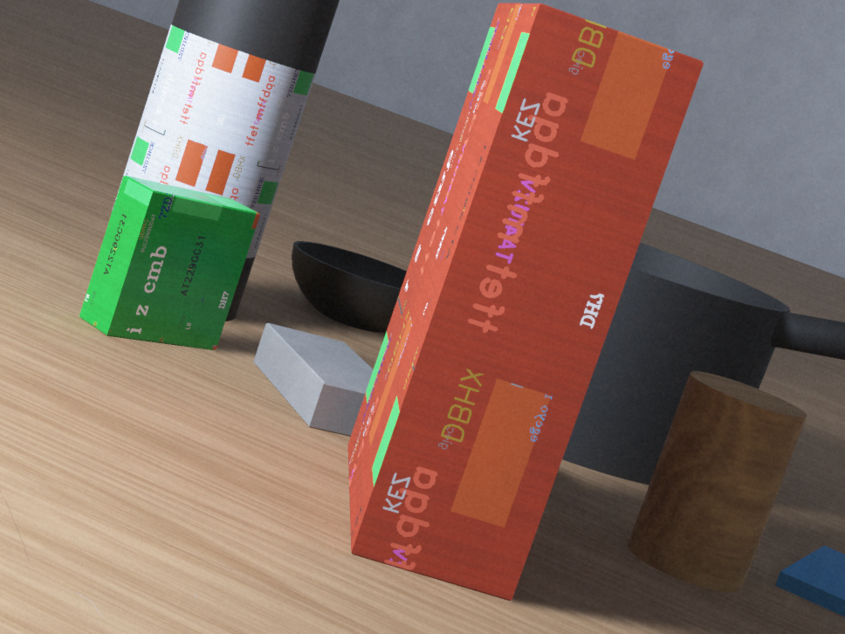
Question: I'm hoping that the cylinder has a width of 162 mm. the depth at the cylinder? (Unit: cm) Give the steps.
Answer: True span ≈ 5.7 cm
Opposite edges: (658, 462), (774, 504)
Span in the image = √((774 − 658)² + (504 − 462)²) = 123 px
Focal length ≈ 1680 px
Depth = focal length × true span / span in the image = 1680 × 5.7 / 123 = 77.9 cm
